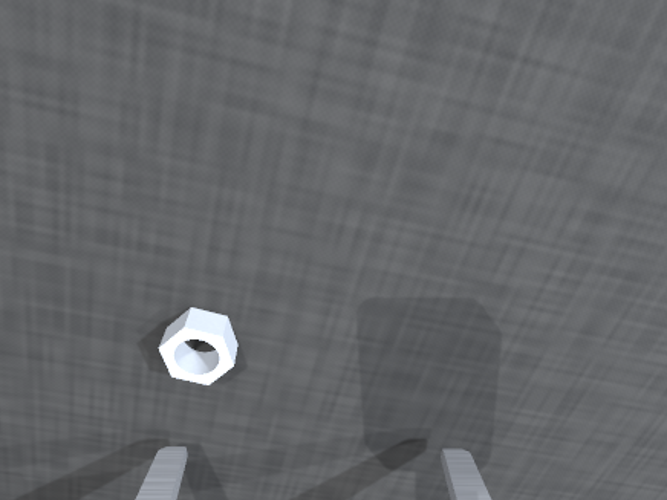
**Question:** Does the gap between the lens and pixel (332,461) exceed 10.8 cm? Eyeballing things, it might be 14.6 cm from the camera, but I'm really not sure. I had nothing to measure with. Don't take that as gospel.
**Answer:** Yes.

